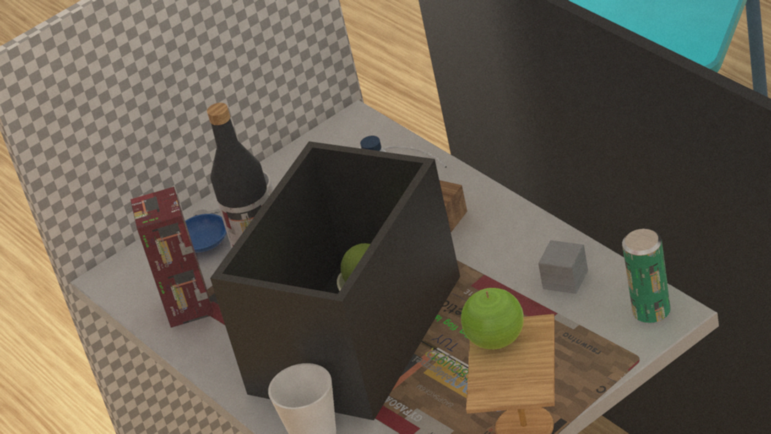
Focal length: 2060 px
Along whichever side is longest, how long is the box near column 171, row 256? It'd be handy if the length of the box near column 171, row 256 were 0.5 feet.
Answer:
about 0.7 feet
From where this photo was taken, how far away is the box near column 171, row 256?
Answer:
about 9.7 feet
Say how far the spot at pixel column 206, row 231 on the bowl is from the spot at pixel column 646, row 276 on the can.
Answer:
about 2.5 feet
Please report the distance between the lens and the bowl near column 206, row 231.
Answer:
about 10.4 feet
